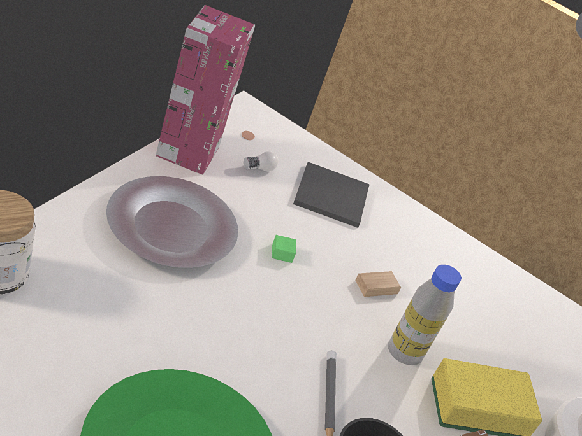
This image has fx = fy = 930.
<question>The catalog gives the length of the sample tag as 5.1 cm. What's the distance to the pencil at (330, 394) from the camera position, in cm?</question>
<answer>The pencil at (330, 394) sits about 100 cm away.</answer>
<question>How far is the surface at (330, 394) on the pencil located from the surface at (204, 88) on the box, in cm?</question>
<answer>About 41.2 cm apart.</answer>
